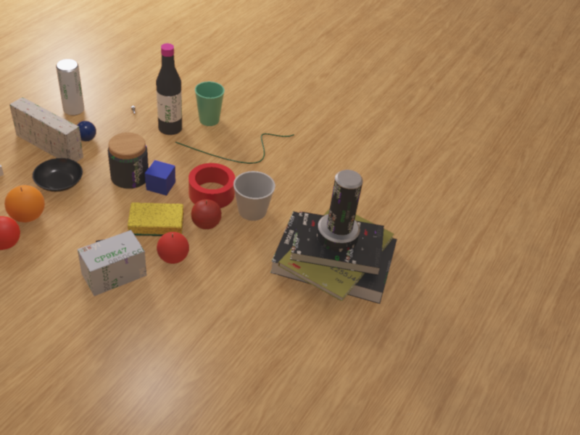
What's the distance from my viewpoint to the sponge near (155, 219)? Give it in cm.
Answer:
150 cm
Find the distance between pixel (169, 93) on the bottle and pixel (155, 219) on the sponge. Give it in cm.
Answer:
34 cm
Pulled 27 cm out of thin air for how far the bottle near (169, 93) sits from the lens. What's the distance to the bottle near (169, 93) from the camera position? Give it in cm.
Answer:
167 cm
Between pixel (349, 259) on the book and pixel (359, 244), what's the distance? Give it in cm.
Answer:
5 cm
